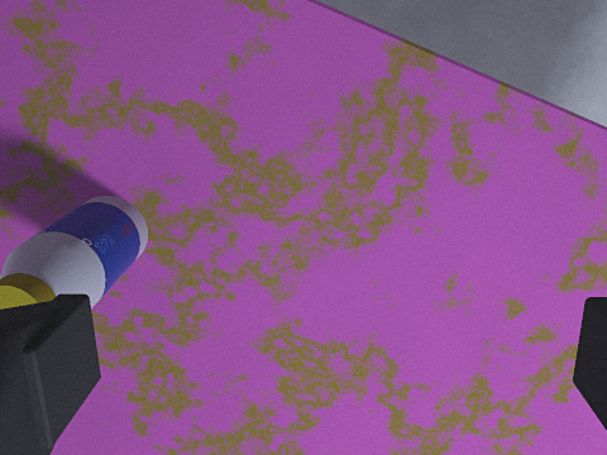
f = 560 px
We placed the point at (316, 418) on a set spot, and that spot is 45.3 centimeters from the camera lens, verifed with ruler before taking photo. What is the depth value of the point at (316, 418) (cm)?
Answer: 45.3
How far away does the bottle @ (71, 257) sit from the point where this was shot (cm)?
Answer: 31.3
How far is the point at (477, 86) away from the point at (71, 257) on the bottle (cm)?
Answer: 26.9
